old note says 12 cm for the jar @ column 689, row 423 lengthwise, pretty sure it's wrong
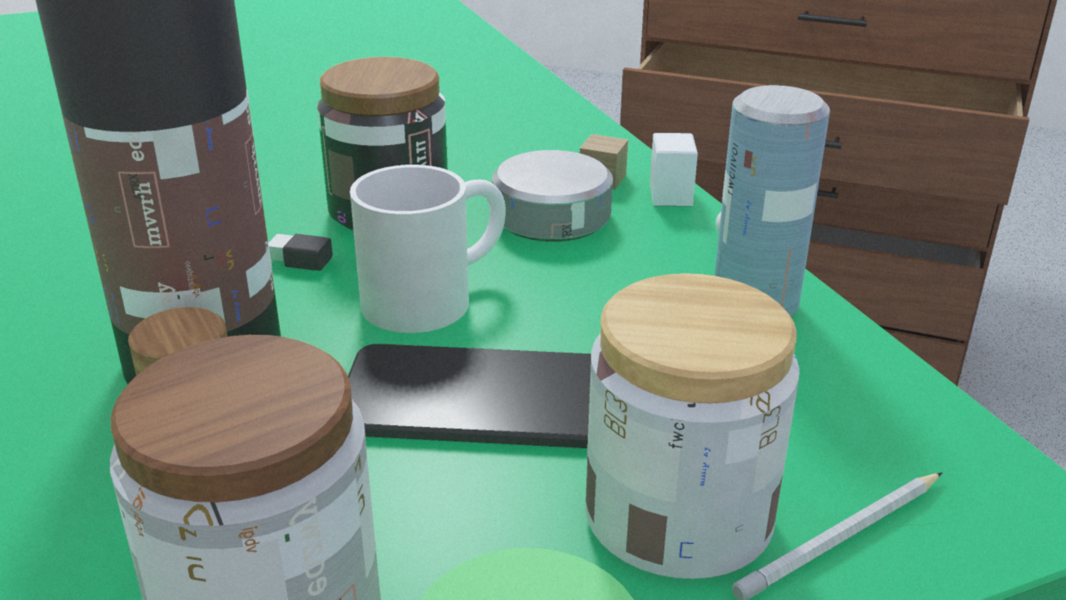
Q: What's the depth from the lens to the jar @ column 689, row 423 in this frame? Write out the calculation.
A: True size ≈ 13.0 cm
Edge pixels: (685, 578), (699, 274)
Apparent size = sqrt((699 - 685)^2 + (578 - 274)^2) = 304 px
Focal length ≈ 1060 px
Depth = focal length * true size / apparent size = 1060 * 13.0 / 304 = 45.3 cm
